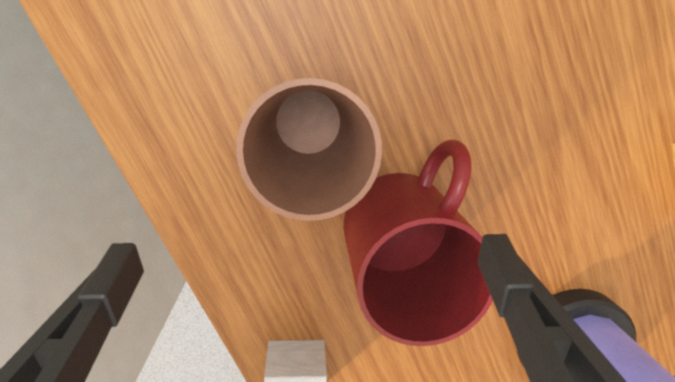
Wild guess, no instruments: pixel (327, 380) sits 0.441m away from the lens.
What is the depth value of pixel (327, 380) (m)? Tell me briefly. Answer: Roughly 0.377m from the viewpoint.
